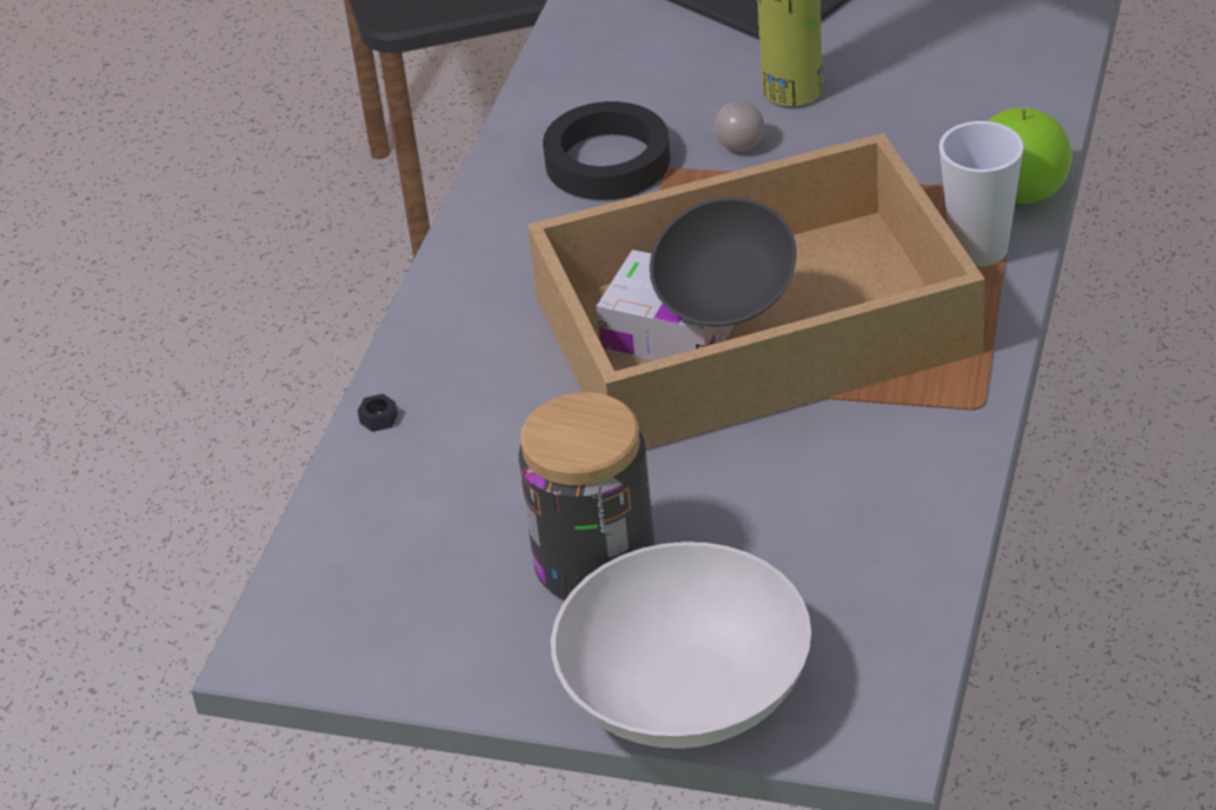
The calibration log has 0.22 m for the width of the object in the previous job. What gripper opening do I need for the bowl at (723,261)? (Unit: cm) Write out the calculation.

Depth ≈ 198.9 cm
Endpoints: (650, 261), (796, 261)
Apparent size = 796 - 650 = 146 px
Focal length ≈ 2610 px
True size = depth × apparent size / focal length = 198.9 × 146 / 2610 = 11.1 cm
